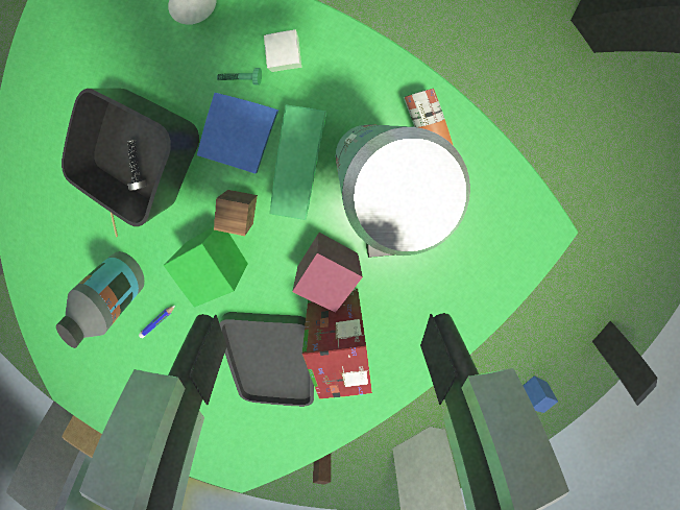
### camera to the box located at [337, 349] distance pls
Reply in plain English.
Measured from the camera, the box located at [337, 349] is 20.7 centimetres away.

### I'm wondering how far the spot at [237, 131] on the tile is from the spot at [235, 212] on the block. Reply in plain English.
Taking depth into account, the spot at [235, 212] on the block and the spot at [237, 131] on the tile are 6.7 centimetres apart.

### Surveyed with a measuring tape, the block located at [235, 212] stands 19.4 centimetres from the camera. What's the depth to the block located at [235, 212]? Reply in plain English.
The camera sees the block located at [235, 212] at a depth of 19.4 centimetres.

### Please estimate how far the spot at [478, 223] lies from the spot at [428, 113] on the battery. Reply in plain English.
The 3D distance between the spot at [428, 113] on the battery and the spot at [478, 223] comes to 11.7 centimetres.

